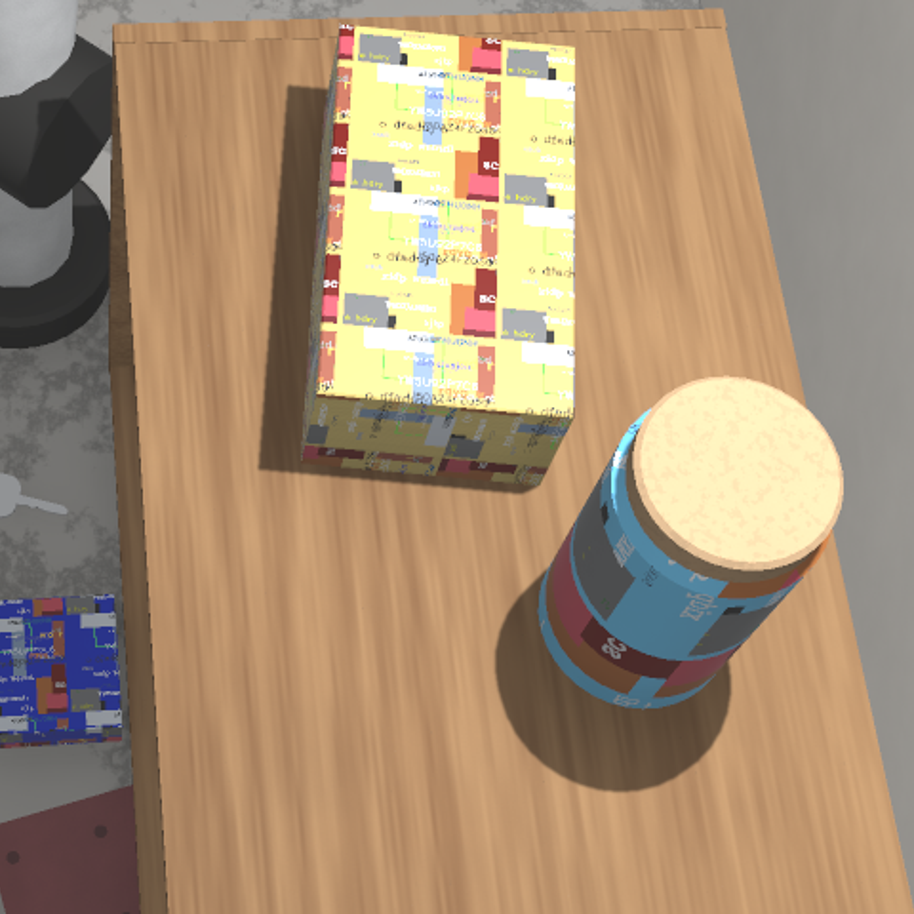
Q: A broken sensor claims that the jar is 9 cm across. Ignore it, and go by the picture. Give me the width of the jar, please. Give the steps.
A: Depth: about 66.7 cm
Edges: (606, 469), (768, 615)
Apparent size = sqrt((768 - 606)^2 + (615 - 469)^2) = 218 px
Focal length: about 2000 px
Physical size = depth * apparent size / focal length = 66.7 * 218 / 2000 = 7.3 cm
